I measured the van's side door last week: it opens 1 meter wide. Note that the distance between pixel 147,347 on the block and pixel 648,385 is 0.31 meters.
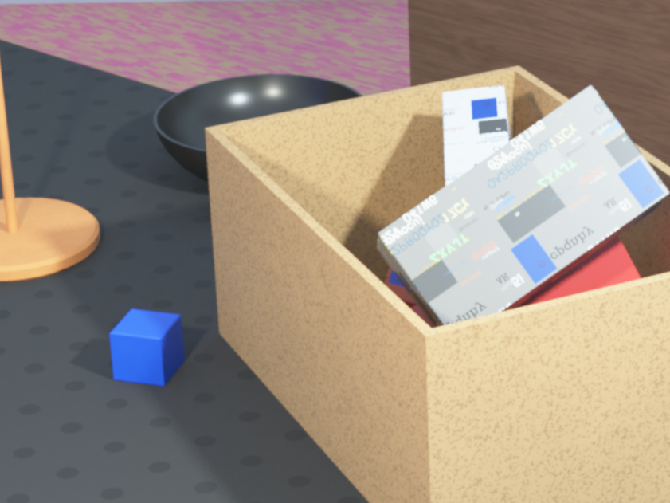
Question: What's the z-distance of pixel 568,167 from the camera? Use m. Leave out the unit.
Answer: 1.2

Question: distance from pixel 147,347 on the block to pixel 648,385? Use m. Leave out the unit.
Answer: 0.31

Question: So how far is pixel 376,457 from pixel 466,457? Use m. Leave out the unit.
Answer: 0.07

